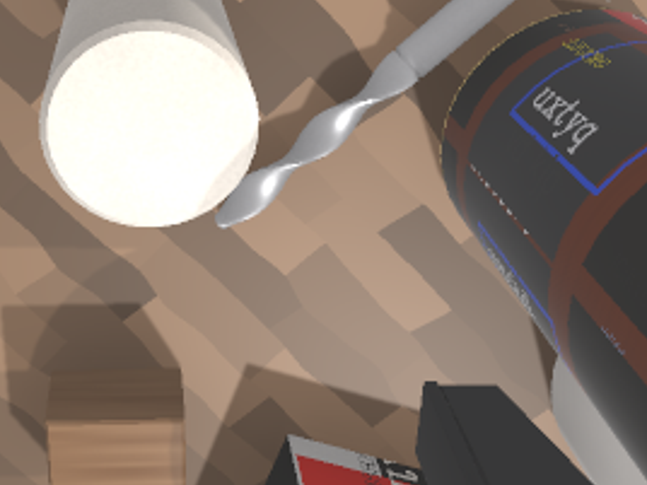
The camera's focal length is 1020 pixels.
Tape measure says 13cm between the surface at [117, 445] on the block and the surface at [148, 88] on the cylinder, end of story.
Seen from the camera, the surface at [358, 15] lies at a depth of 24.6cm.
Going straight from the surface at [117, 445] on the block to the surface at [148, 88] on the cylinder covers 13cm.
